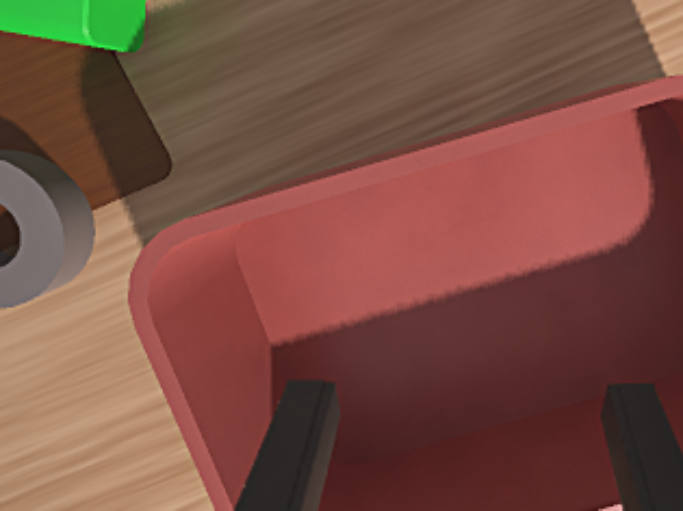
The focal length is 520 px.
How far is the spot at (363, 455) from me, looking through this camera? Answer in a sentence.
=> It's roughly 0.281 m from the lens.
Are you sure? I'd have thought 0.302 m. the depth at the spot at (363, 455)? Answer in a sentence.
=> It's 0.281 m away.
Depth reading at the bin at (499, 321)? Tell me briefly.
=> Close to 0.246 m.
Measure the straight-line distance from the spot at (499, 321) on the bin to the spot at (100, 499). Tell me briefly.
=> Around 0.223 m, point to point.
